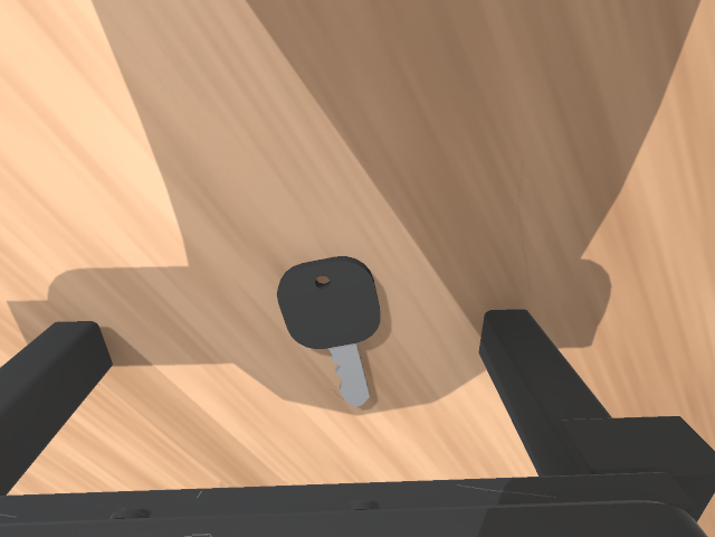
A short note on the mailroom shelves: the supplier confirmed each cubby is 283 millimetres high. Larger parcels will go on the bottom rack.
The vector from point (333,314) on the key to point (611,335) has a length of 84 millimetres.
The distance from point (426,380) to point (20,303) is 119 millimetres.
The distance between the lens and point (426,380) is 123 millimetres.
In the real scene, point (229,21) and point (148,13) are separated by 16 millimetres, point to point.
